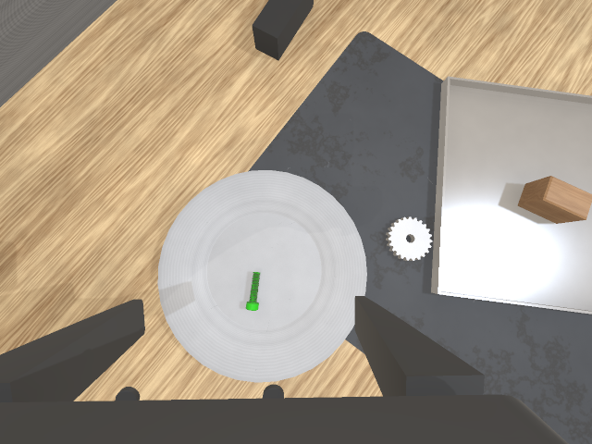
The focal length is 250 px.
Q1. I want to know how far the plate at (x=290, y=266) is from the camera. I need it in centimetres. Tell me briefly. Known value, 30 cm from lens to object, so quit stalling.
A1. It's 30 cm, as stated.

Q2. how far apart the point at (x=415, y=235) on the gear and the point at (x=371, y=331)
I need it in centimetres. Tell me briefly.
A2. 22.8 cm

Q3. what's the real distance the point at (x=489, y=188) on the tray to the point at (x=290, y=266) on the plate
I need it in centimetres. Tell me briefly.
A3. 27.1 cm

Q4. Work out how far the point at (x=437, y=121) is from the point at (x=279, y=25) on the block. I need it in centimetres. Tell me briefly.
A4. It comes to 23.6 cm.

